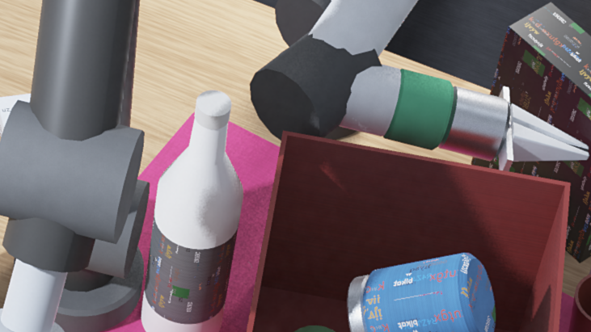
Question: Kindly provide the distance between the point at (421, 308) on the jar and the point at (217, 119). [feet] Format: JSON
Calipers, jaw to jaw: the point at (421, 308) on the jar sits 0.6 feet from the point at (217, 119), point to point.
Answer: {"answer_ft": 0.6}

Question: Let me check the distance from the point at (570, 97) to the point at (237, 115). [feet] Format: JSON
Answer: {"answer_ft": 0.9}

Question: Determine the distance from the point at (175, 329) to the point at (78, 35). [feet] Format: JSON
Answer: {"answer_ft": 1.2}

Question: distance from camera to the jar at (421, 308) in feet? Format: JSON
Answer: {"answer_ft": 5.5}

